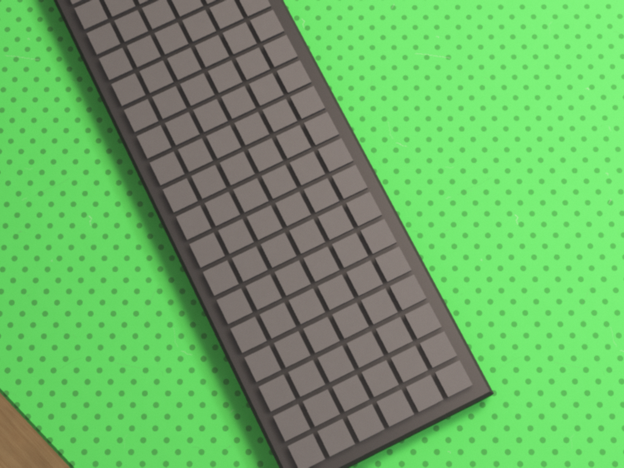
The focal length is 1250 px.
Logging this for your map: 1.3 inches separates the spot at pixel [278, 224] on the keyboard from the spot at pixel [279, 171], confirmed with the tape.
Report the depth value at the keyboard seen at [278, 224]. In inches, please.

29.1 inches

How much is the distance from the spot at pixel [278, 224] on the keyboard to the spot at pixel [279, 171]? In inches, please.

1.3 inches

